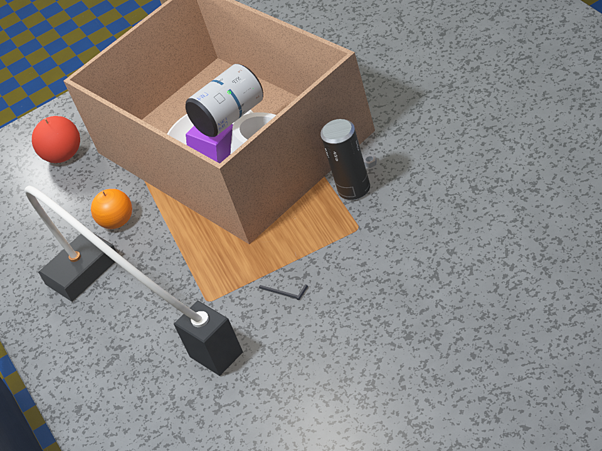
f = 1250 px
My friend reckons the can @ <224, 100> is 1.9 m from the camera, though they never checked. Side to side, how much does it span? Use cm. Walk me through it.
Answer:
Distance from the camera ≈ 197.6 cm
Edge pixels: (210, 81), (238, 118)
Span in the image = √((238 − 210)² + (118 − 81)²) = 46 px
True span = distance from the camera × span in the image / focal length = 197.6 × 46 / 1250 = 7.3 cm
